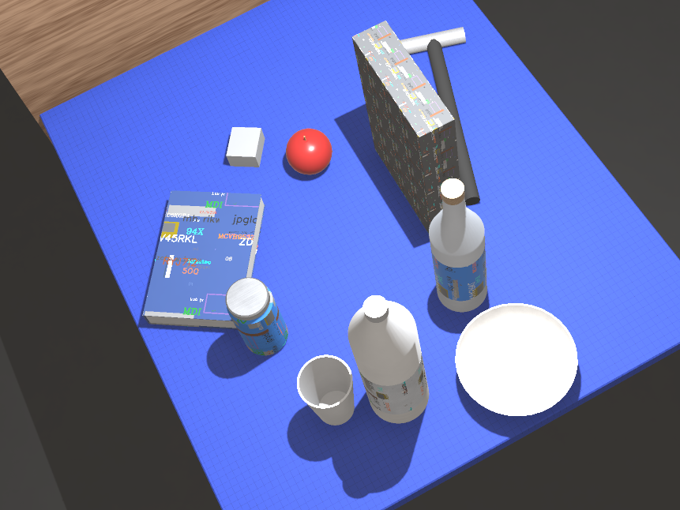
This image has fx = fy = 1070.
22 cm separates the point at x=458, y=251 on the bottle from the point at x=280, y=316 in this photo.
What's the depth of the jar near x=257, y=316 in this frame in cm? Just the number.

112

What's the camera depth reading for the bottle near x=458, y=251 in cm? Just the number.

107

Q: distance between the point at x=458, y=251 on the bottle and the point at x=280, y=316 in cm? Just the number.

22

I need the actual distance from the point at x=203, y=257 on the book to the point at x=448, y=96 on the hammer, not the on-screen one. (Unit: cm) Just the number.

36

